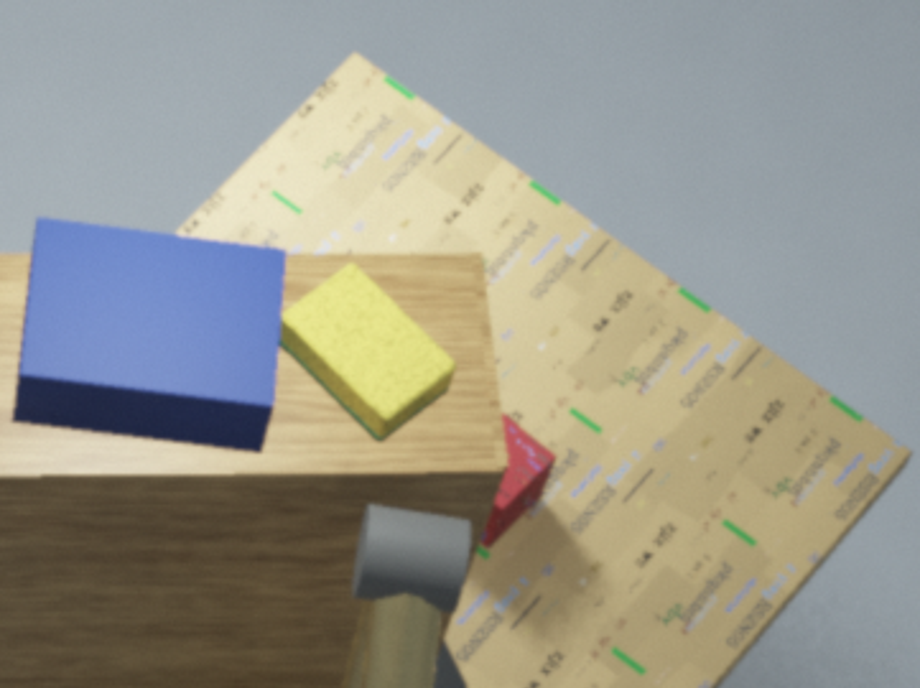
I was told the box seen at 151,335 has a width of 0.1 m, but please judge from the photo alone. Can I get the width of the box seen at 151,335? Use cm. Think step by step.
Depth ≈ 277.1 cm
Edge pixels: (22, 319), (275, 351)
Size in pixels = √((275 − 22)² + (351 − 319)²) = 255 px
Focal length ≈ 4260 px
Real size = depth × size in pixels ÷ focal length = 277.1 × 255 ÷ 4260 = 16.6 cm
